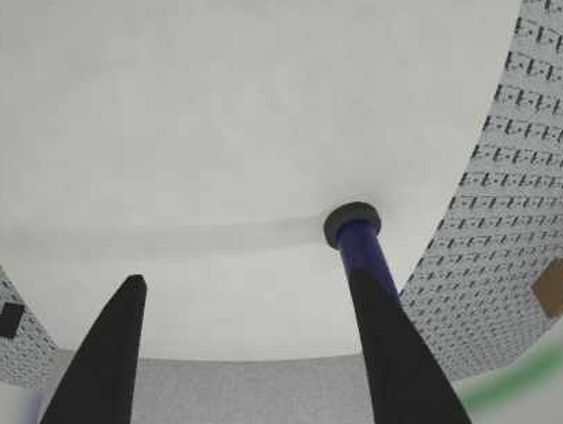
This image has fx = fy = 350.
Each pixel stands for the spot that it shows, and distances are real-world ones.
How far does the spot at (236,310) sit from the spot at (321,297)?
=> 6.7 in
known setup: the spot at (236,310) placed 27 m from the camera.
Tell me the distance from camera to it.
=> That 27 m doesn't fit this picture. I'd estimate 26.6 in.
